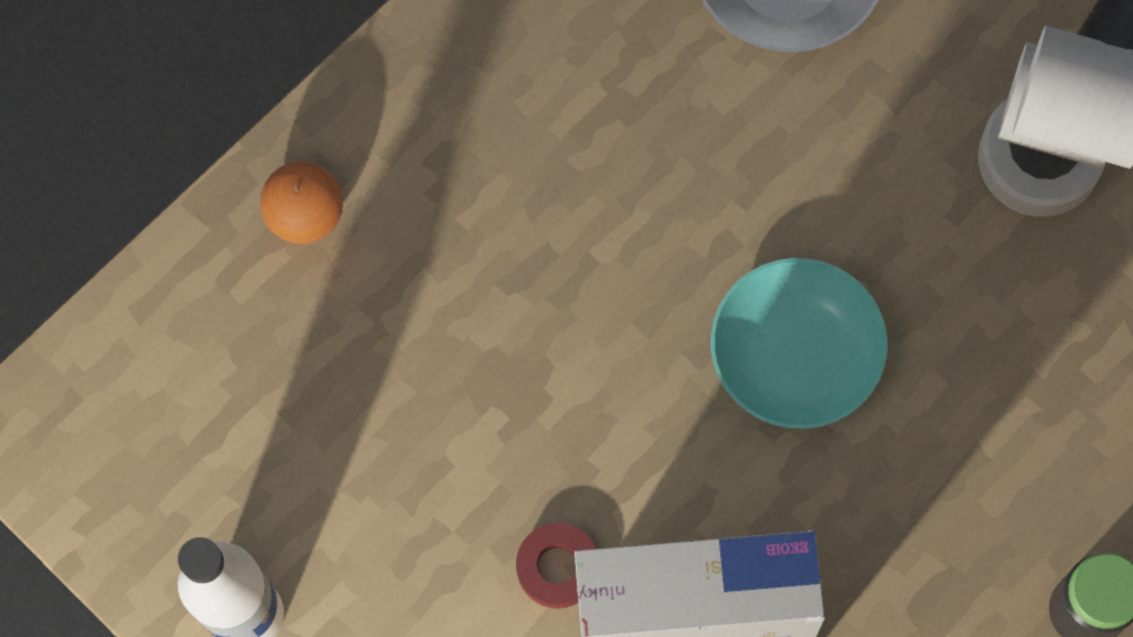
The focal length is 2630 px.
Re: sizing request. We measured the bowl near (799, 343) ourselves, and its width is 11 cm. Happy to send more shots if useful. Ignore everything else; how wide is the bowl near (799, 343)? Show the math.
Actual size ~ 11.0 cm (from the question)
So the width is 11.0 cm.
